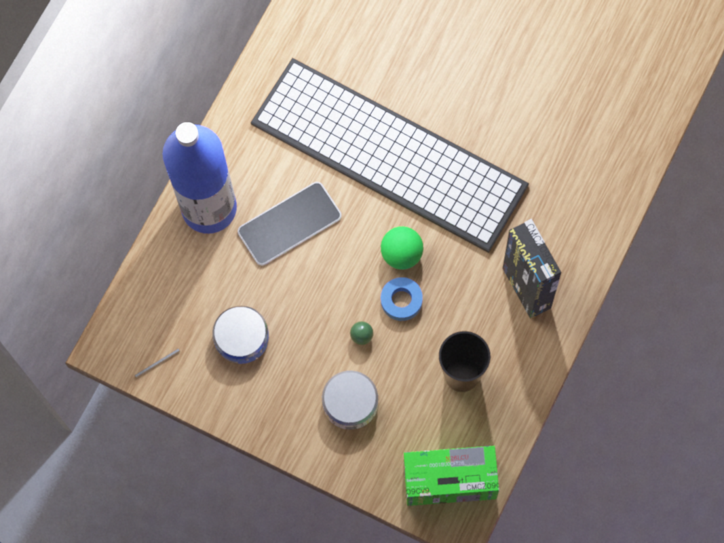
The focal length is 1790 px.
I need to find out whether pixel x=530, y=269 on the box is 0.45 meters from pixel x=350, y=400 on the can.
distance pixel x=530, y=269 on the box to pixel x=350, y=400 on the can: 0.34 meters
